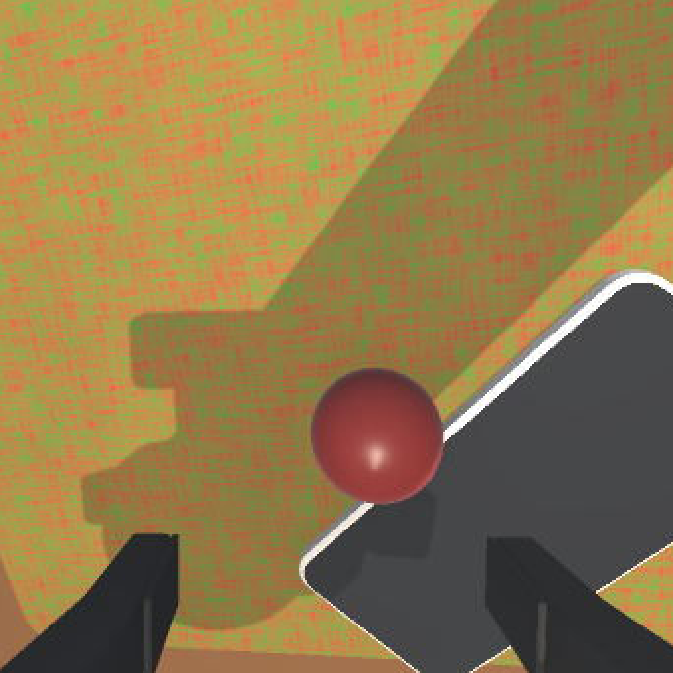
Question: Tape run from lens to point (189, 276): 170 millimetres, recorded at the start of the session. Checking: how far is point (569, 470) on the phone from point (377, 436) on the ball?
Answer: 70 millimetres

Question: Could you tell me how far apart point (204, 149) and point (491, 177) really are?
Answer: 86 millimetres

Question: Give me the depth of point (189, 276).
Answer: 170 millimetres

